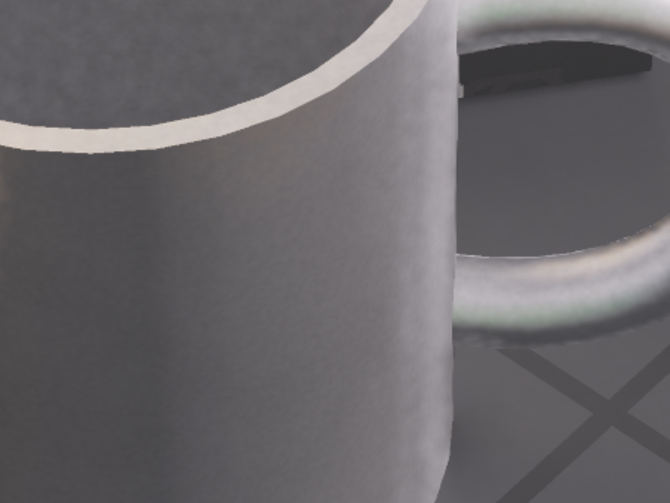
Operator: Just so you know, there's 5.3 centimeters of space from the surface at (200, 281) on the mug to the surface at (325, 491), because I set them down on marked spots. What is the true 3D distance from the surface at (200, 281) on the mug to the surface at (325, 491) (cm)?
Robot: 5.3 cm
